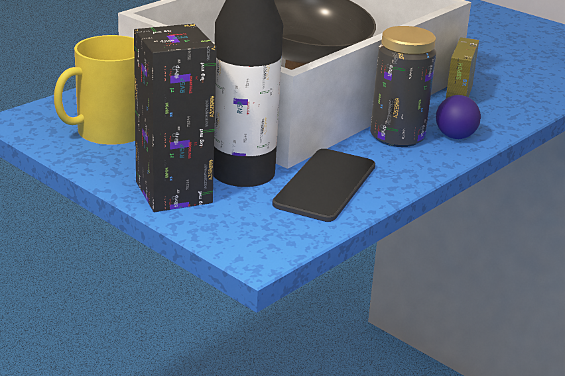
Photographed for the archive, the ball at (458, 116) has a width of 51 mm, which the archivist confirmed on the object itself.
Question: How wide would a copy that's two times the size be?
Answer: 102 mm

